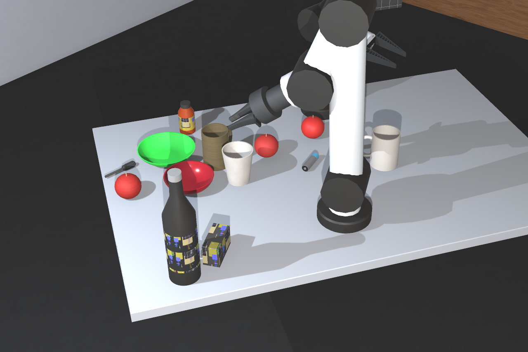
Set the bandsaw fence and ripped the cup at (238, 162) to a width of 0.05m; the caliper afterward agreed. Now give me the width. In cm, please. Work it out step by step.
Actual size = 5.0 cm (from the question)
So the width is 5.0 cm.
